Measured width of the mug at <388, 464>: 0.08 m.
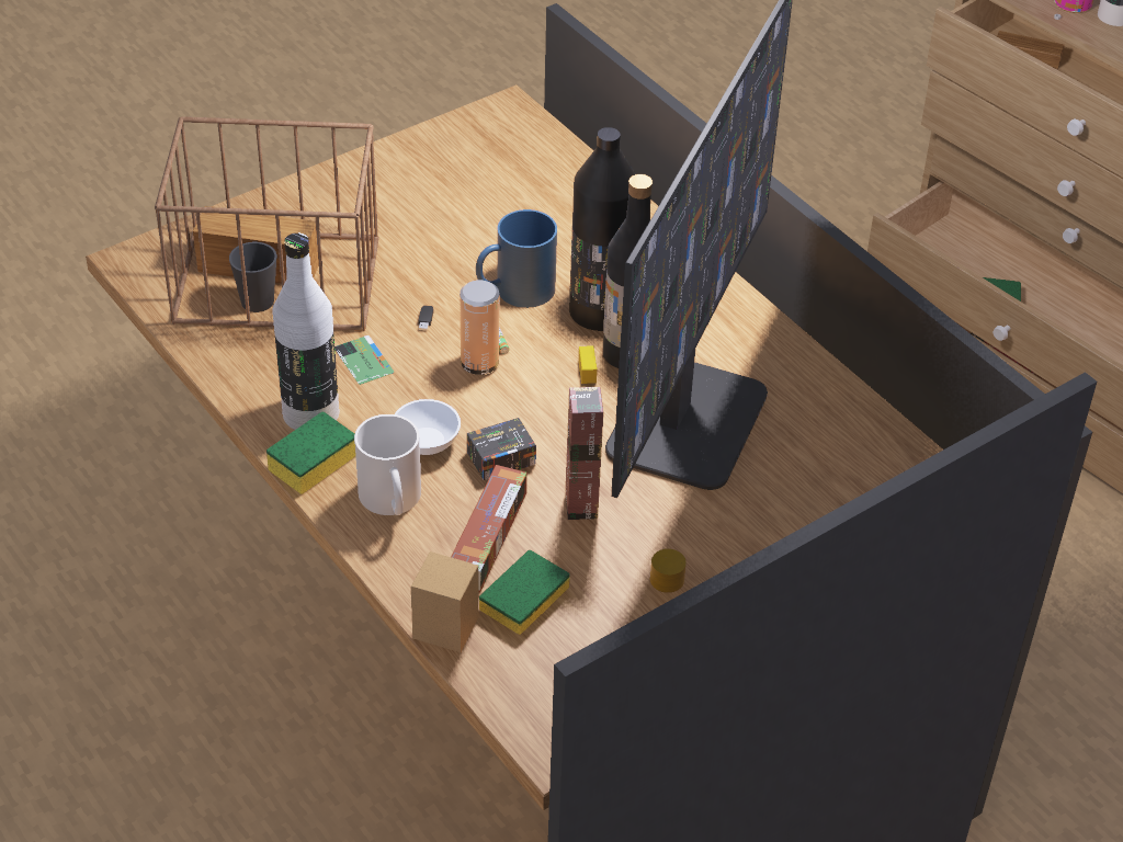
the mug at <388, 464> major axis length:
0.13 m
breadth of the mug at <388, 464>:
0.08 m
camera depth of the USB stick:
2.96 m
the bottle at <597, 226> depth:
2.83 m
